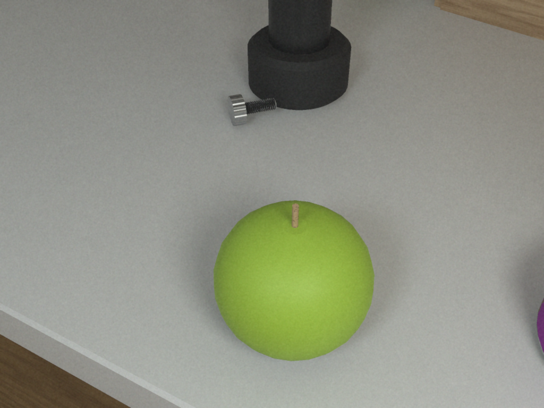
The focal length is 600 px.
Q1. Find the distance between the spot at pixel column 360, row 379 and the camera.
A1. approximately 24.9 cm

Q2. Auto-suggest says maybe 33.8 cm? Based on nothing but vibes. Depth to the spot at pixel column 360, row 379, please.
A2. approximately 24.9 cm

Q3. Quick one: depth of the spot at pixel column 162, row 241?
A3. approximately 30.9 cm

